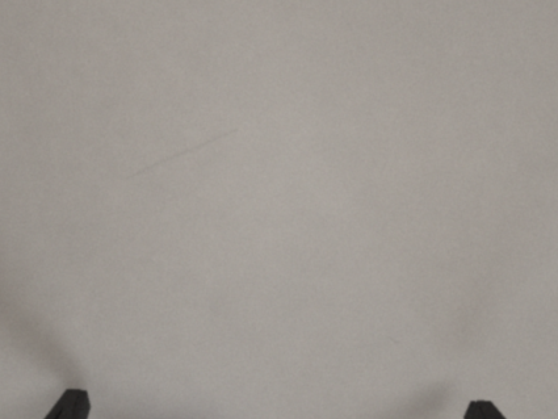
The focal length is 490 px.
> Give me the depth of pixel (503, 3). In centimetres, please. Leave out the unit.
8.7
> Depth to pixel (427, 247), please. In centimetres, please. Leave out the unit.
11.6
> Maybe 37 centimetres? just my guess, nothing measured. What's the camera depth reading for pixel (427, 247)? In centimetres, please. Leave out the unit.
11.6
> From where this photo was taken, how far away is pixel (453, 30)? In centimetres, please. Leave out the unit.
8.9
